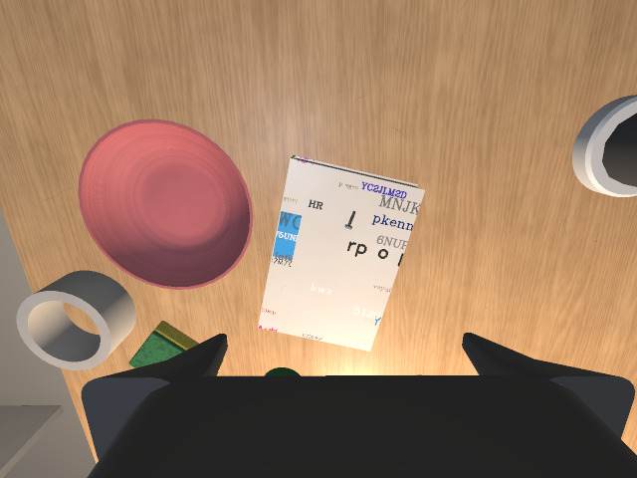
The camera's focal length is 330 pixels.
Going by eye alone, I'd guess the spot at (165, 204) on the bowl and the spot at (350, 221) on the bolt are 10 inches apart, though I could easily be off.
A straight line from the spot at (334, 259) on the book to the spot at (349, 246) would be 0.8 inches long.
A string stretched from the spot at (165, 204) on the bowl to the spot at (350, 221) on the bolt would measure 7.6 inches.
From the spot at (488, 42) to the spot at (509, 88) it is 1.7 inches.
